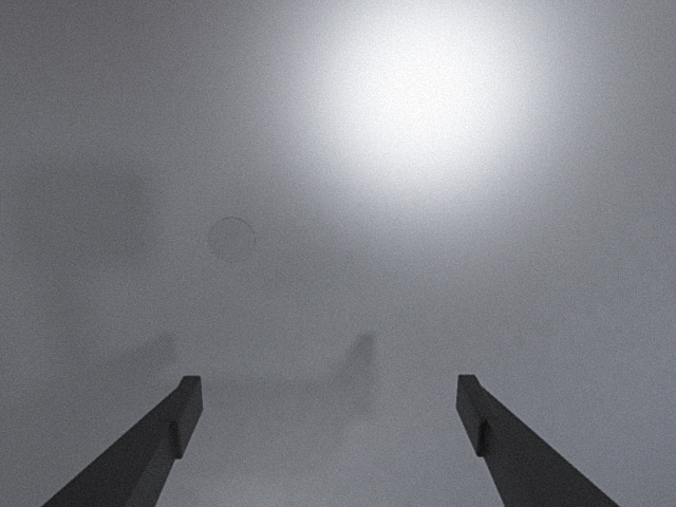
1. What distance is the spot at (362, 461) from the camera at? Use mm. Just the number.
310
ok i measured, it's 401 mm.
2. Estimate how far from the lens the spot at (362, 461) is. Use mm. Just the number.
401
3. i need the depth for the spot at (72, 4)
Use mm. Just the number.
319
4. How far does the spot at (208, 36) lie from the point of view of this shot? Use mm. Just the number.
325
